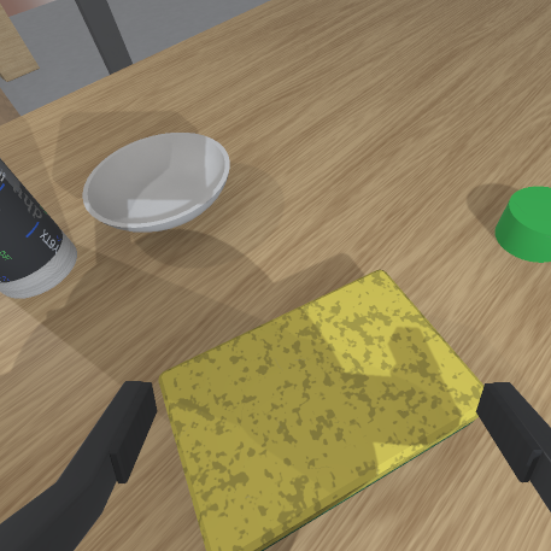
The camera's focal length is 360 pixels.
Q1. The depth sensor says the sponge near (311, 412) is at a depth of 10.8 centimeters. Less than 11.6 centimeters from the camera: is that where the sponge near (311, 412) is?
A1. Yes

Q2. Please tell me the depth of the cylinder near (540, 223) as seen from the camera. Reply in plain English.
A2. It's 14.6 centimeters away.

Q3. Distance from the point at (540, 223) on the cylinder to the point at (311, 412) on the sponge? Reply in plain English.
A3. It comes to 12.4 centimeters.

